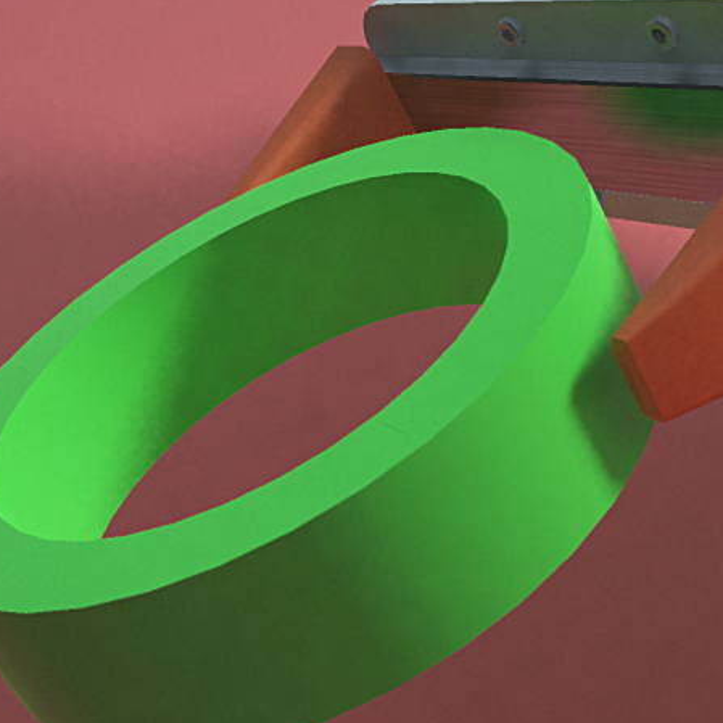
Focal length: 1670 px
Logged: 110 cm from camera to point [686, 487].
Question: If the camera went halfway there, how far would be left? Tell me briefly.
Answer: That comes to 55 cm.

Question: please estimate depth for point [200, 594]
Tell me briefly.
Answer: The range from the camera to point [200, 594] is 13.2 cm.

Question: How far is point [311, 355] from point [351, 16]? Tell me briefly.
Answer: The 3D distance between point [311, 355] and point [351, 16] comes to 73.6 cm.

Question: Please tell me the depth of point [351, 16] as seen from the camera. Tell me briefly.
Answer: Measured from the camera, point [351, 16] is 188.1 cm away.

